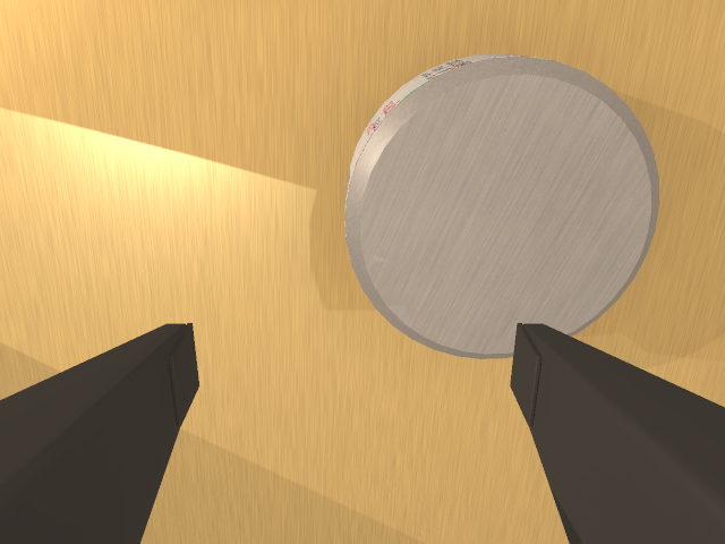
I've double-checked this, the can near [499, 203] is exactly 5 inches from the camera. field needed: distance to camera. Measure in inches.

5 inches

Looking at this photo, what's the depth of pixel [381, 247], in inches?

5.1 inches

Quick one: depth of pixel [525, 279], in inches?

5.3 inches

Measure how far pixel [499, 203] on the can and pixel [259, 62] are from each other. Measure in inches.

2.7 inches

